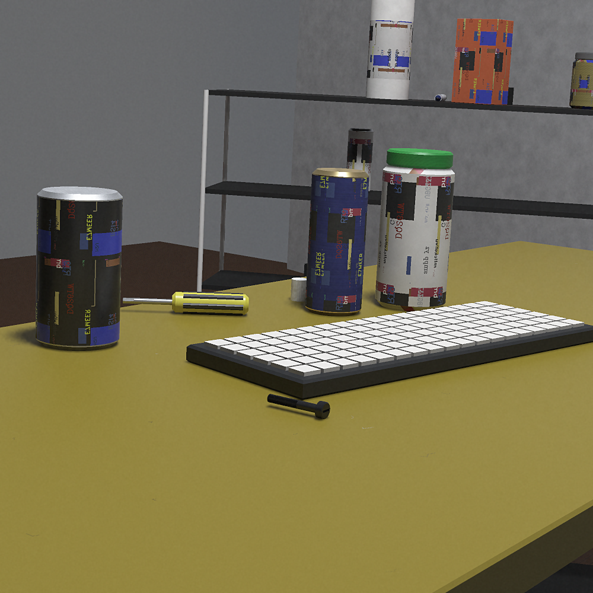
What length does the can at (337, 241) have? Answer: 13.5 cm.
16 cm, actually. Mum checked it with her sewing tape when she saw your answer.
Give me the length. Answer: 16 cm.
